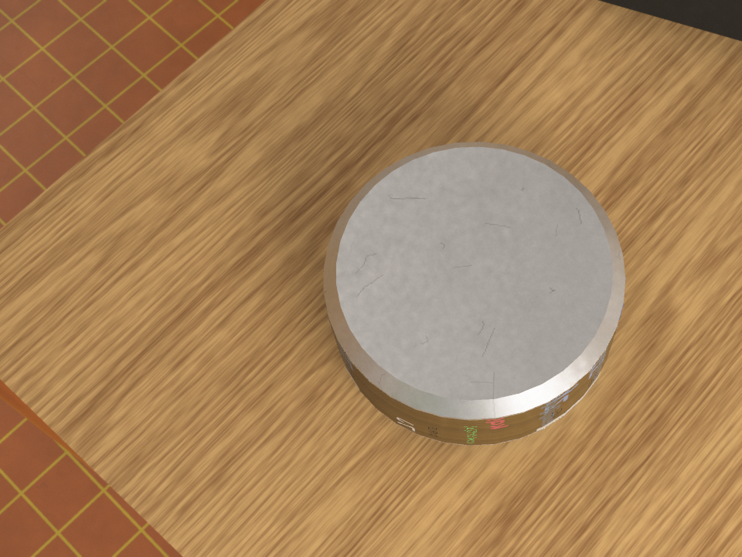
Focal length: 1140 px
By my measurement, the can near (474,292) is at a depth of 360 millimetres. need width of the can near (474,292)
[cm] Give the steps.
Distance from the camera ≈ 36.0 cm (given)
Edge pixels: (324, 293), (624, 293)
Span in the image = 624 - 324 = 300 px
True span = distance from the camera · span in the image / focal length = 36.0 · 300 / 1140 = 9.5 cm
